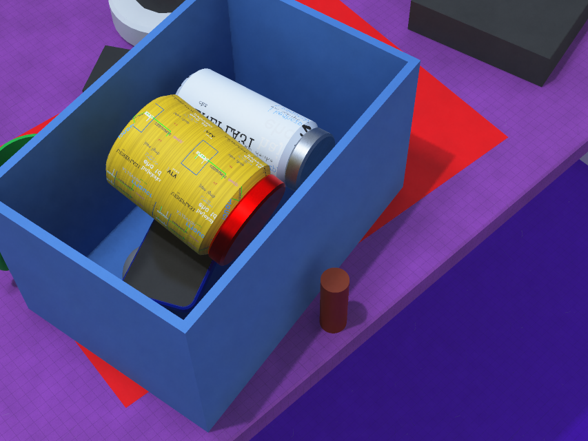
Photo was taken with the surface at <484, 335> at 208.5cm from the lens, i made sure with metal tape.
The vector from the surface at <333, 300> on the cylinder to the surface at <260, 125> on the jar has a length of 17.8cm.
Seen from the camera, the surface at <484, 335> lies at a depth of 208.5cm.
